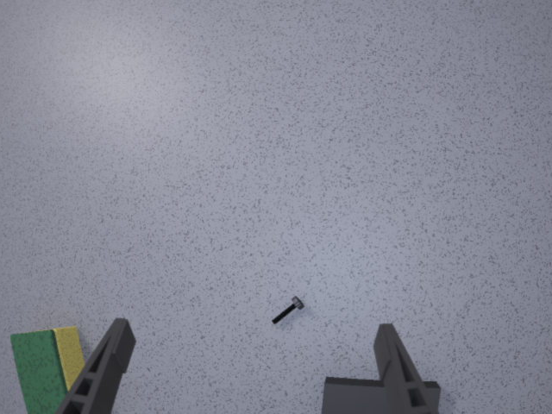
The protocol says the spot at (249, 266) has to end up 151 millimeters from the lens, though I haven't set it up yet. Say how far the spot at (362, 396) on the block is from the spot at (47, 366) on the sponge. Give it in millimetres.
239 millimeters.
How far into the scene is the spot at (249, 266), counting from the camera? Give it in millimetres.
260 millimeters.
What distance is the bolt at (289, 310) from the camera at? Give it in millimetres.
244 millimeters.
